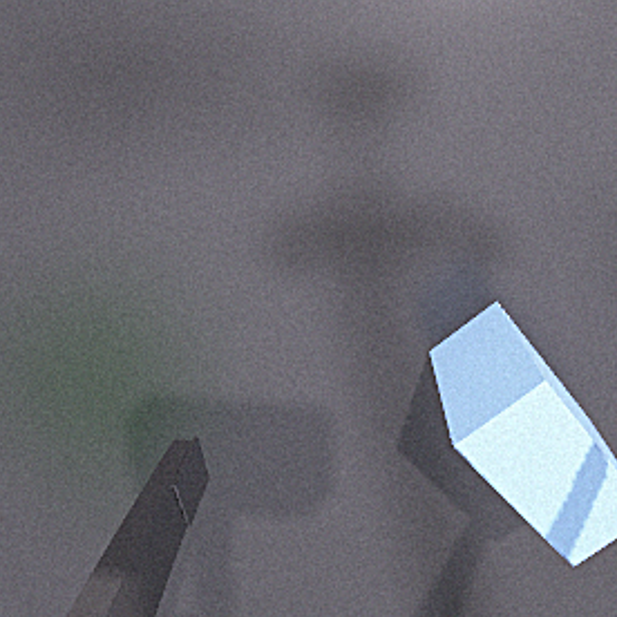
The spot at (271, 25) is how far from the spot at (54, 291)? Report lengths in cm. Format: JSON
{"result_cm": 12.1}
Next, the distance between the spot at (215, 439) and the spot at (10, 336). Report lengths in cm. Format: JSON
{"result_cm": 9}
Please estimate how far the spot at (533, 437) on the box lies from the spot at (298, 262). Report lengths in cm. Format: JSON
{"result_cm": 9.4}
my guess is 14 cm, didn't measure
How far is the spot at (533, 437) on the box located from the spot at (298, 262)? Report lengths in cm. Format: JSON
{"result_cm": 9.4}
